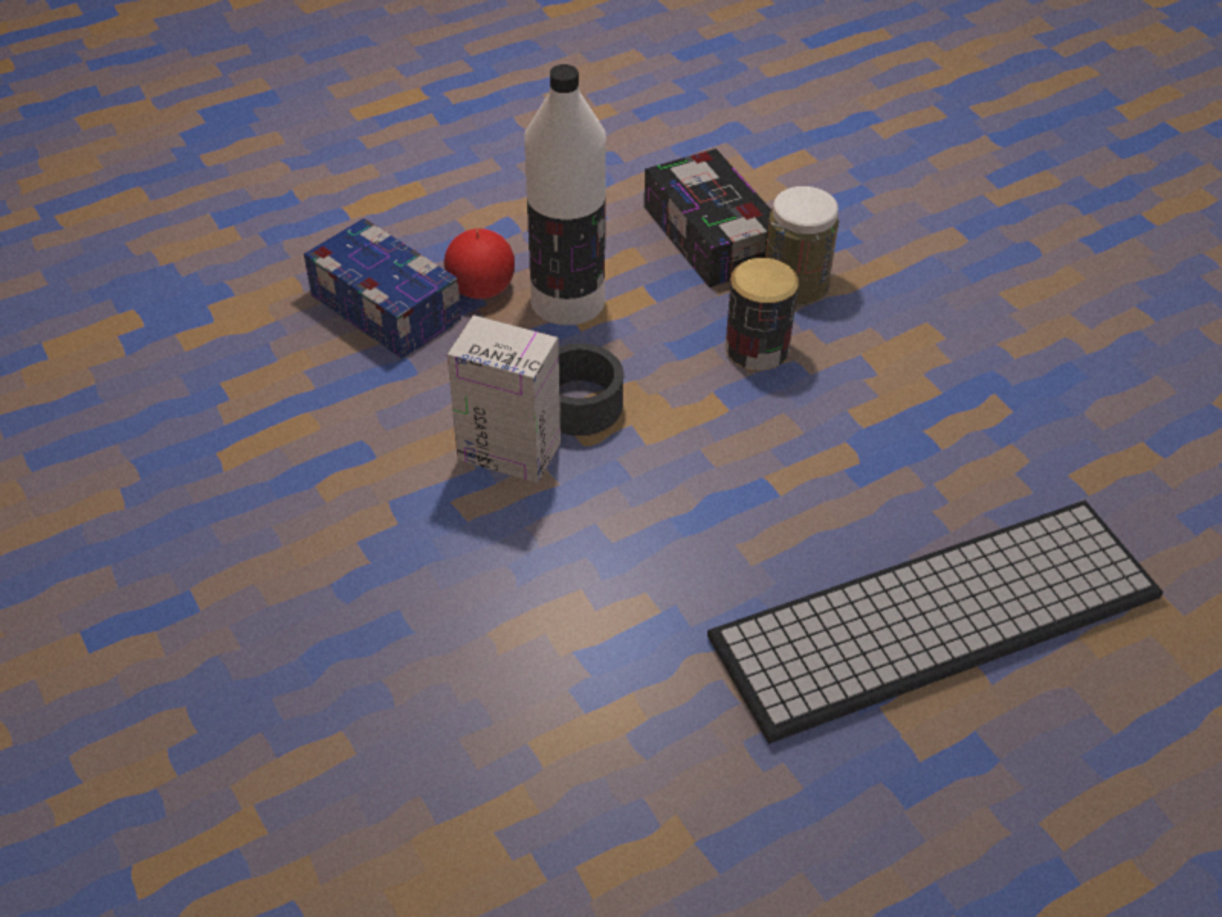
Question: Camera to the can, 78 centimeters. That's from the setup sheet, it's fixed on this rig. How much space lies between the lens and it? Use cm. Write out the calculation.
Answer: Depth ≈ 78.0 cm (from the question)
So the depth is 78.0 cm.
